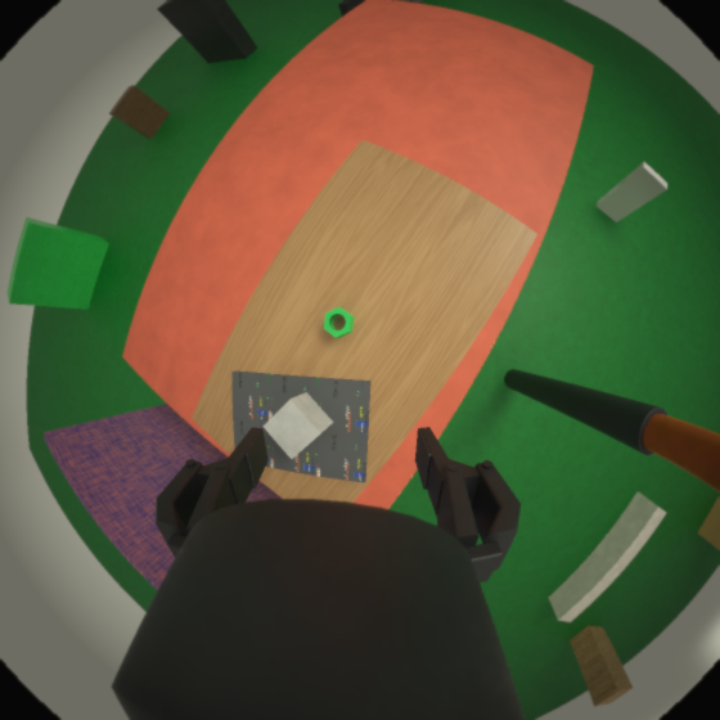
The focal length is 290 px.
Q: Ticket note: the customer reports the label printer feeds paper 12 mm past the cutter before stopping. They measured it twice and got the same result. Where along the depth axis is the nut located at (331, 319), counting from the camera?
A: 419 mm
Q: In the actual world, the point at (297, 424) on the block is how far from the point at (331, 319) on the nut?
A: 158 mm
